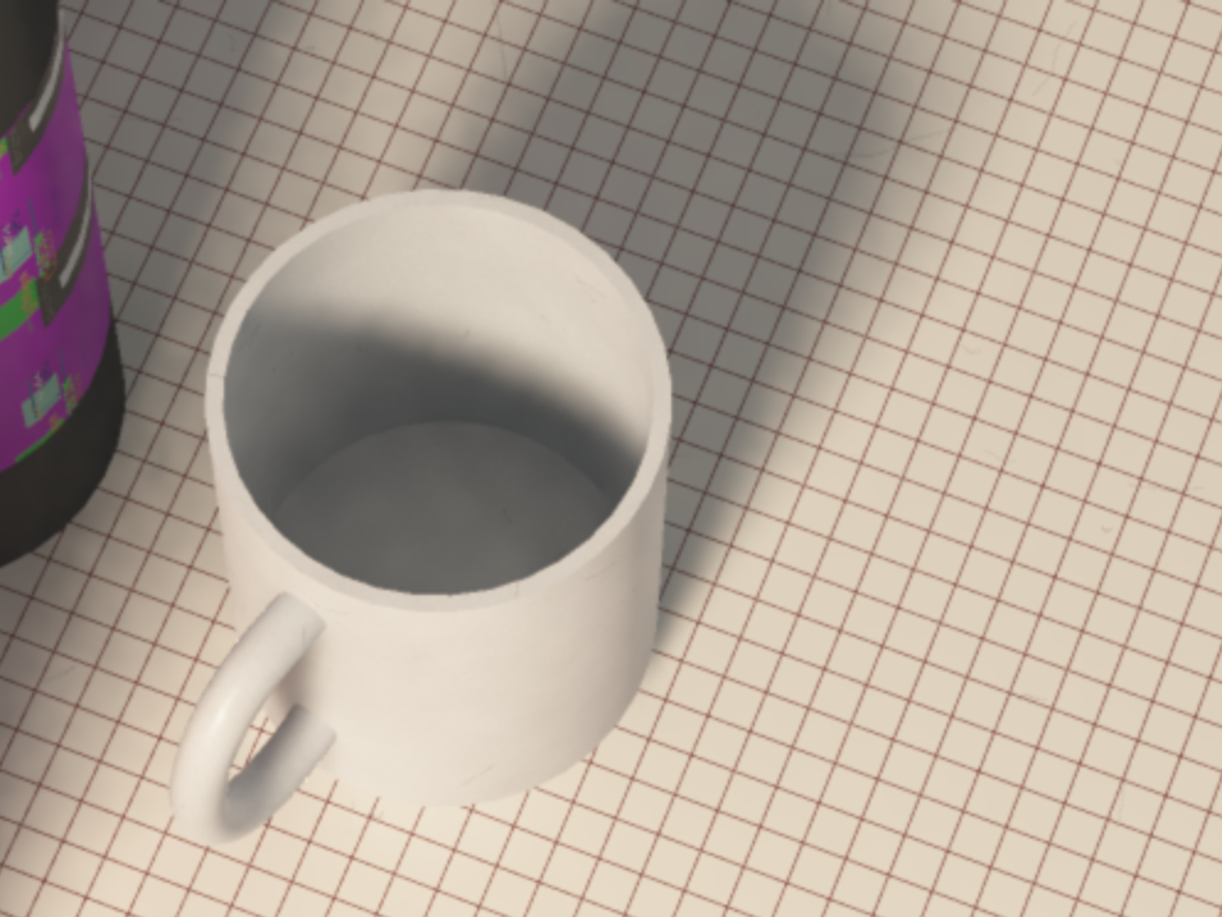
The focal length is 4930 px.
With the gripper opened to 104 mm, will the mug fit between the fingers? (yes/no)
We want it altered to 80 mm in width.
Yes
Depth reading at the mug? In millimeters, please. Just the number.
933
